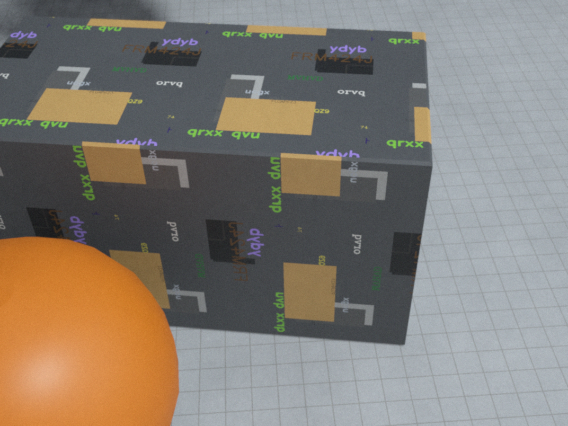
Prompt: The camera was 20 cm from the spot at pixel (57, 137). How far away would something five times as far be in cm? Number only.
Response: 100

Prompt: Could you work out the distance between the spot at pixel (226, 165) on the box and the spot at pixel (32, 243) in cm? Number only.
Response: 5.4

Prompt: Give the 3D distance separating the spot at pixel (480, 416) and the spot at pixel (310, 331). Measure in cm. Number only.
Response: 5.9

